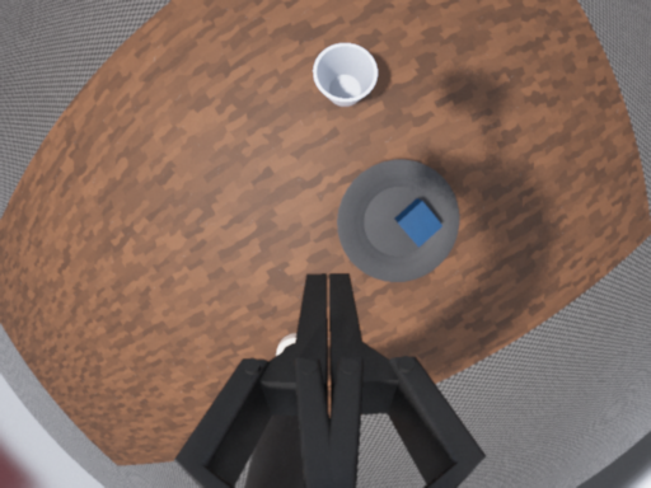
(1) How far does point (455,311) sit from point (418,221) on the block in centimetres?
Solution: 21.3 cm.
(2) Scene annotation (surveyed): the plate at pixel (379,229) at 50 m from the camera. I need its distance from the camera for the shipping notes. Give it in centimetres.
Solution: It looks closer to 50.1 cm, so I'd double-check that 50 m.
